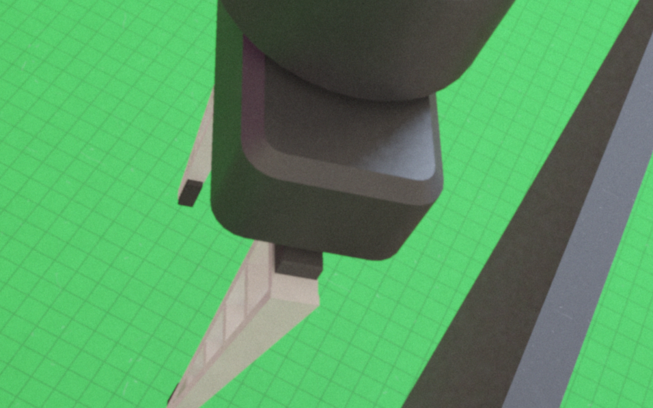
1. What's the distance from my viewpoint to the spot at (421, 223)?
Roughly 1620 millimetres.
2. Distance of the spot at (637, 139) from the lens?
Roughly 596 millimetres.
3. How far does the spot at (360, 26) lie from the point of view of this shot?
Roughly 285 millimetres.
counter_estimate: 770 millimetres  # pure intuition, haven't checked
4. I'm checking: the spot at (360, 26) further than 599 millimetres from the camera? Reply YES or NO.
NO.
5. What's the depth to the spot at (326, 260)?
Roughly 1550 millimetres.
